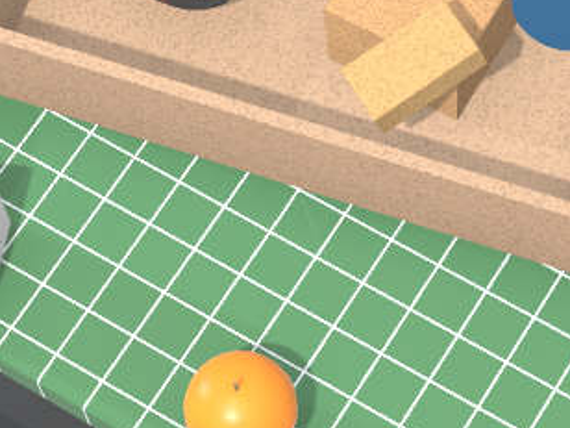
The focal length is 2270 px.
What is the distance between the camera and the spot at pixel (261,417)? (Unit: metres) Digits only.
1.26

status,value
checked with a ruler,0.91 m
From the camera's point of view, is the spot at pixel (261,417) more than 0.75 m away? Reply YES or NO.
YES

